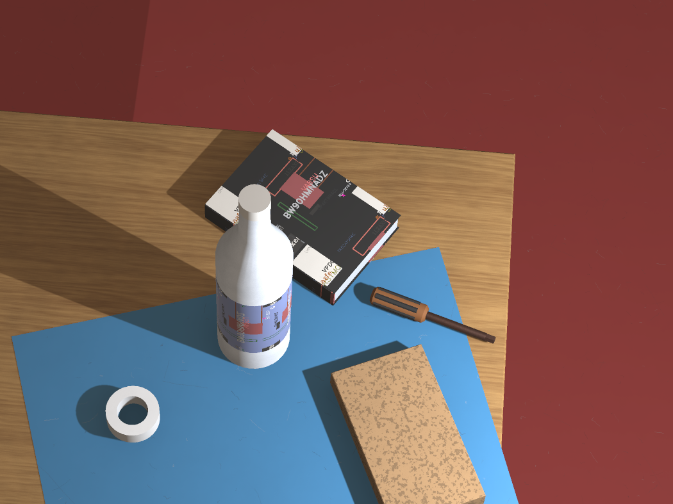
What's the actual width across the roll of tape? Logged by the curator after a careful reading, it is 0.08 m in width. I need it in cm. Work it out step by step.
True size ~ 8.0 cm, as given
Answer: 8.0 cm
